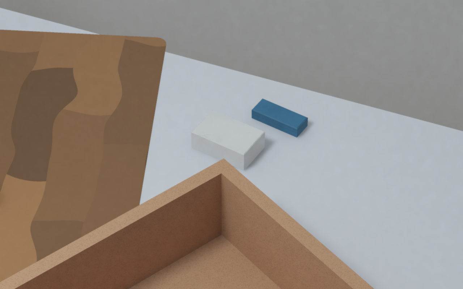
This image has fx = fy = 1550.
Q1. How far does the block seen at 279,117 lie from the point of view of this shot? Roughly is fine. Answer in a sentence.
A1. The range from the camera to the block seen at 279,117 is 139 cm.

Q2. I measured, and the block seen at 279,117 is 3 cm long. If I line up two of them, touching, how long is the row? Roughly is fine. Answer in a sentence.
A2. That would be 6 cm.

